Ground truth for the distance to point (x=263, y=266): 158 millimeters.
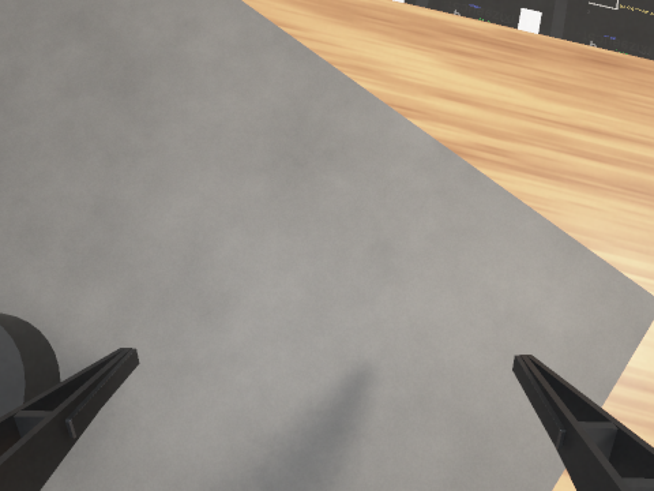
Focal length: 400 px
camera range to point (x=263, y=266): 158 millimeters.
